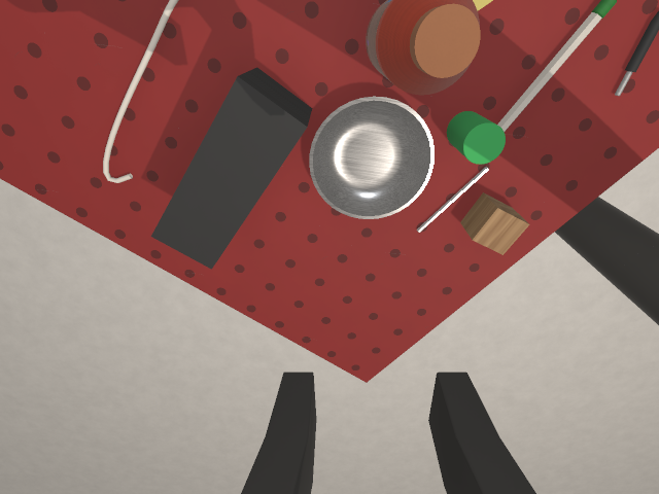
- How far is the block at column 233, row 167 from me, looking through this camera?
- roughly 25.9 cm
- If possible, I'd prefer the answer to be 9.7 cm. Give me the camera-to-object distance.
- roughly 25.9 cm
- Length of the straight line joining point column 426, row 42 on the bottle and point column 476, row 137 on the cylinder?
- roughly 11.9 cm
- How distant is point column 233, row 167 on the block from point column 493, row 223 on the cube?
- roughly 22.2 cm
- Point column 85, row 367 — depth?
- roughly 159.7 cm
